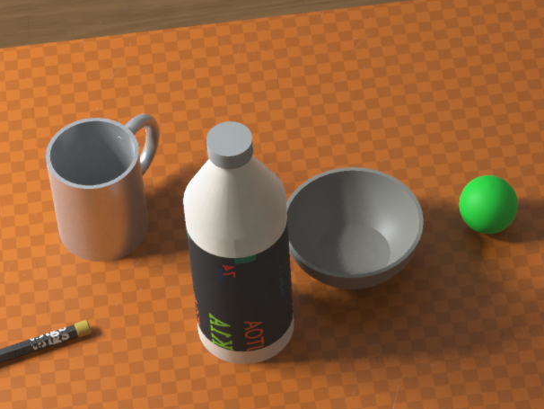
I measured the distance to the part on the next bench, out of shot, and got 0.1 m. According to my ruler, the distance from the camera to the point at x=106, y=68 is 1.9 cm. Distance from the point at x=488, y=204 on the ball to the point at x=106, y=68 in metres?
about 0.34 m

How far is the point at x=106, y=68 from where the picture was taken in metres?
It looks closer to 1.93 m, so I'd double-check that 1.9 cm.

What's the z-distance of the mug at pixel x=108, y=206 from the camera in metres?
about 1.76 m

